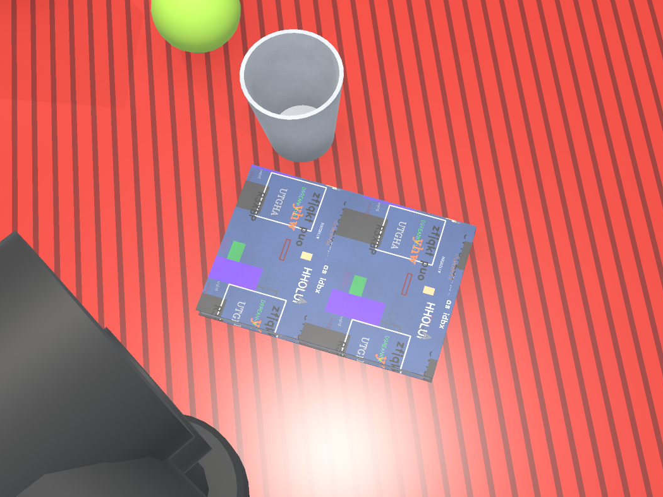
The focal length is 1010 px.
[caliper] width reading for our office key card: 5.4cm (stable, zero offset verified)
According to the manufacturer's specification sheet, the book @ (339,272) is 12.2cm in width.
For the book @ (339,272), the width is 12.2cm.
